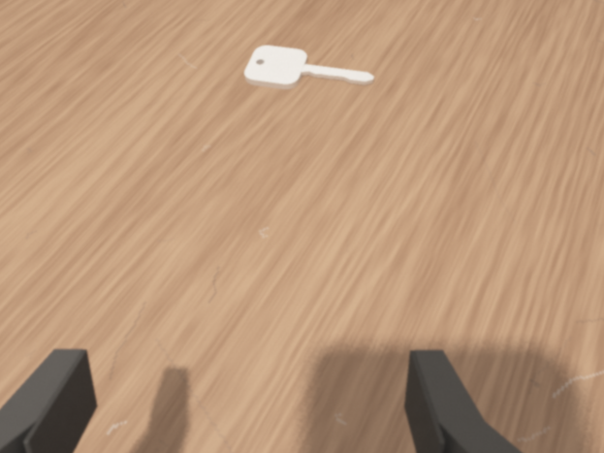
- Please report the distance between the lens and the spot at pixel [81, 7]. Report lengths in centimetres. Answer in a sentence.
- It's about 26.5 cm away.
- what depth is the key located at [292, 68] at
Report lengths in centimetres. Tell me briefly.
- About 22.4 cm from the camera.
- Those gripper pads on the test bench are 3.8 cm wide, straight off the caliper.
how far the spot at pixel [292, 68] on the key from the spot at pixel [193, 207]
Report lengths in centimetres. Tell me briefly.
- roughly 8.1 cm
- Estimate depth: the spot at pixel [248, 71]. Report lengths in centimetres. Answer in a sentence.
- The camera is 22.4 cm from the spot at pixel [248, 71].
